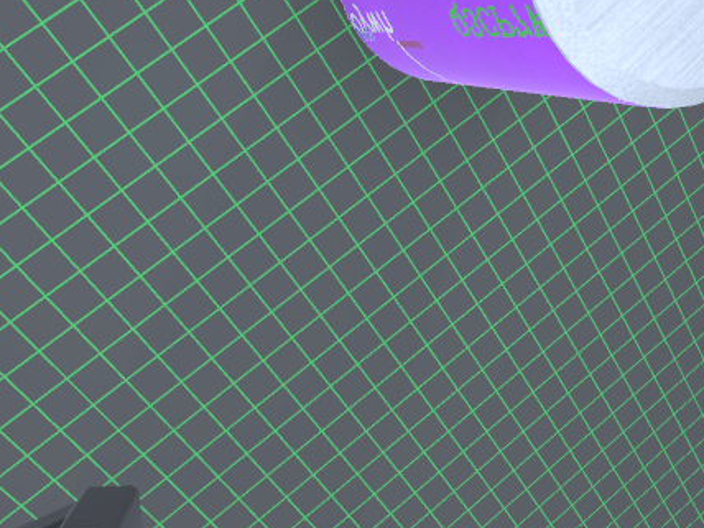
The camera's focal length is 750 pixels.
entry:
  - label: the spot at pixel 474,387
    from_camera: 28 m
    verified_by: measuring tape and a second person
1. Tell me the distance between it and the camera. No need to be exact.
That 28 m doesn't fit this picture. I'd estimate 28 cm.
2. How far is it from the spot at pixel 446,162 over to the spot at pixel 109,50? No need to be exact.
about 11 cm
